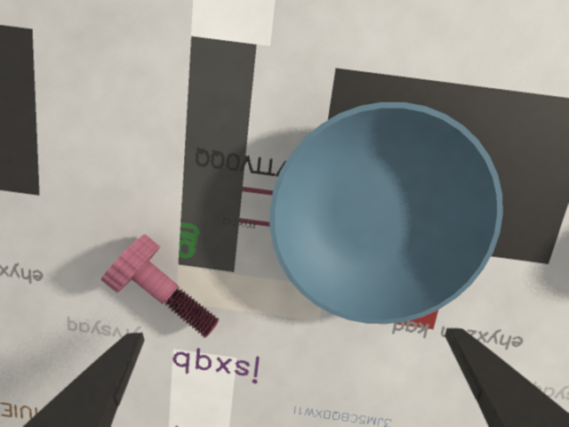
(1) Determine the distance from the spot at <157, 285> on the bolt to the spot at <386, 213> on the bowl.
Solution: They're about 15.2 centimetres apart.
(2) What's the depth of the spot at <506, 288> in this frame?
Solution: 25.4 centimetres, roughly.
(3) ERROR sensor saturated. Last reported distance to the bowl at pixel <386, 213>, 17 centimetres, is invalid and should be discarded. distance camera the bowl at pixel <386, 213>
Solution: The camera is 24.1 centimetres from the bowl at pixel <386, 213>.
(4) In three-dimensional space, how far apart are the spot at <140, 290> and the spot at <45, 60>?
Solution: Roughly 15.9 centimetres in a straight line.
